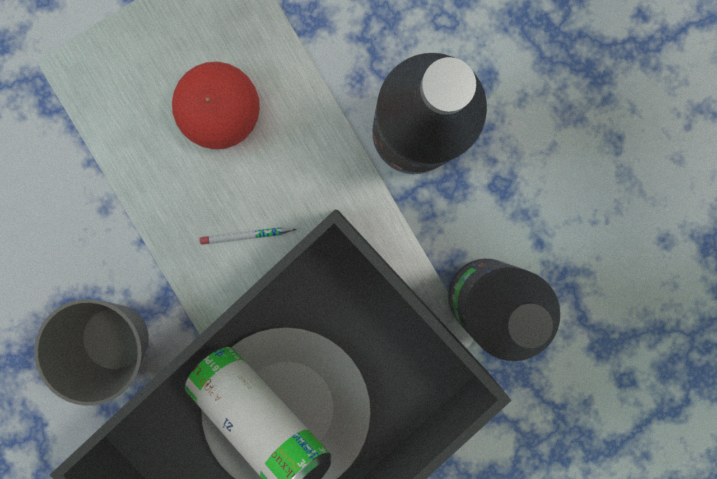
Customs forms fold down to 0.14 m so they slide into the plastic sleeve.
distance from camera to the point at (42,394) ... 0.805 m.
